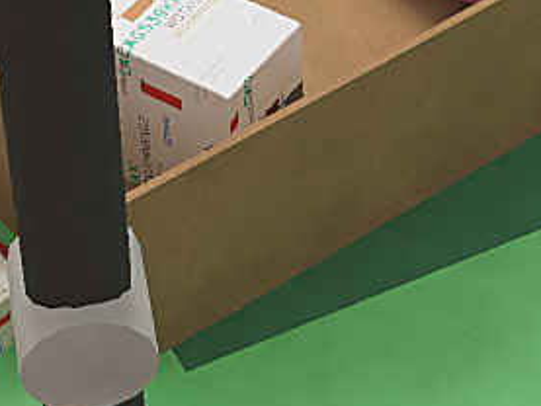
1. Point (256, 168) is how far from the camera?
Somewhere near 104.8cm.
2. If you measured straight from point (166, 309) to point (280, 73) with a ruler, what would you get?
~13.7cm
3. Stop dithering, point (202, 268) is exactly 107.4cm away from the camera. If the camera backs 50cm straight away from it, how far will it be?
That would be 157.4cm.
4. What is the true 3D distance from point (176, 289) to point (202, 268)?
1.6cm
